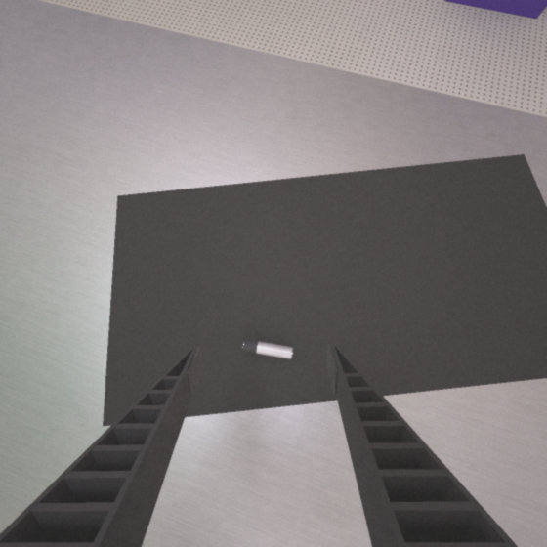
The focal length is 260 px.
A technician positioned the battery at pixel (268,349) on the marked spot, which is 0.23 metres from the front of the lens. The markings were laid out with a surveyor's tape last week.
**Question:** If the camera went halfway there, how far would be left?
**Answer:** 0.115 metres.

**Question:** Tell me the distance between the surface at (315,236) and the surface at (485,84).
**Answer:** 1.562 metres.

